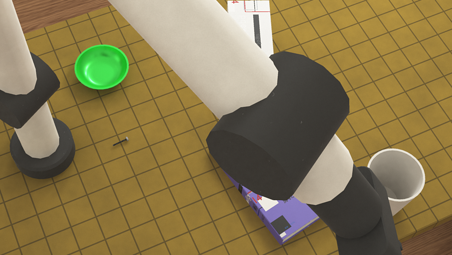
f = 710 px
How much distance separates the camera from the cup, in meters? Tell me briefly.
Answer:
Around 1.068 m.
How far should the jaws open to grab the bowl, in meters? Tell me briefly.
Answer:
The bowl: about 0.089 m.
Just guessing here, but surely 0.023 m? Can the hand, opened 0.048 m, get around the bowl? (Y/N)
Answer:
N
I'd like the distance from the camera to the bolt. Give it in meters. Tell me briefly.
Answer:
Roughly 1.122 m from the viewpoint.
